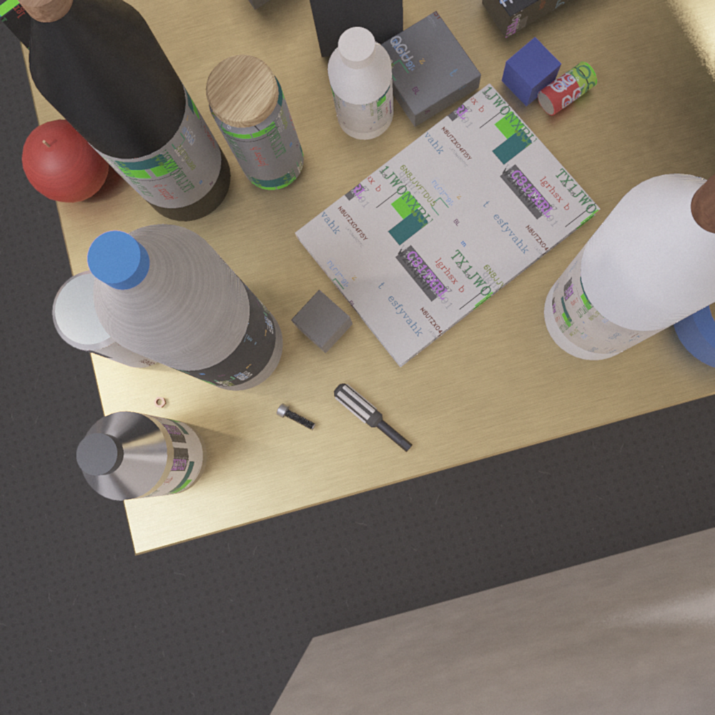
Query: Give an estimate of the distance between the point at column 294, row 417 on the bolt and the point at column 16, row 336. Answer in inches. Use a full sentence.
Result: As the crow flies, the point at column 294, row 417 on the bolt to the point at column 16, row 336 is 46.3 in.
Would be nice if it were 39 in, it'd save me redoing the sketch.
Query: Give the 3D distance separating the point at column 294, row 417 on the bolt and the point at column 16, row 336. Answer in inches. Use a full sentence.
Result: As the crow flies, the point at column 294, row 417 on the bolt to the point at column 16, row 336 is 46.3 in.
